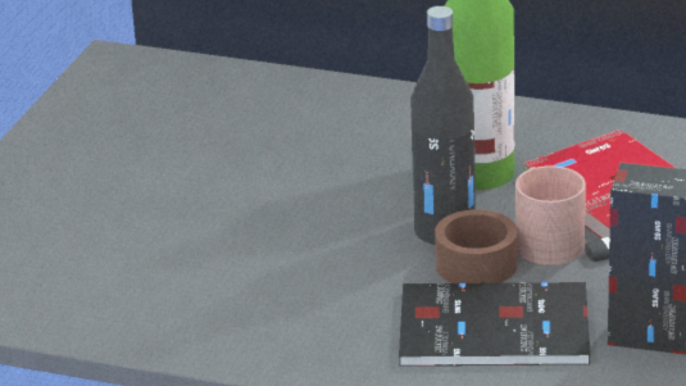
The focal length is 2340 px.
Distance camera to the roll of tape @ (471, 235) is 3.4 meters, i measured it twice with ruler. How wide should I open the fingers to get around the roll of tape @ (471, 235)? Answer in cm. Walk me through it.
Distance = 340.0 cm (given)
Opposite edges: (436, 246), (516, 246)
Size in the image = 516 − 436 = 80 px
Physical size = distance × size in the image / focal length = 340.0 × 80 / 2340 = 11.6 cm
